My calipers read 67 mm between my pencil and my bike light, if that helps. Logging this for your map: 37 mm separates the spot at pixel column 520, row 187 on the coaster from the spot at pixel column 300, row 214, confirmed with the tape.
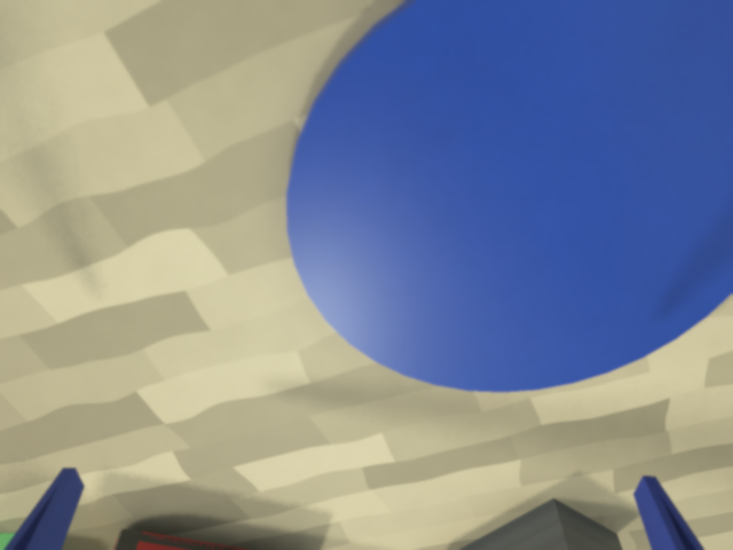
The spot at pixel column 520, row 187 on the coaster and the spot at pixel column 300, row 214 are 37 mm apart.
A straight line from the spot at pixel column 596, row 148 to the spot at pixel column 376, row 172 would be 35 mm long.
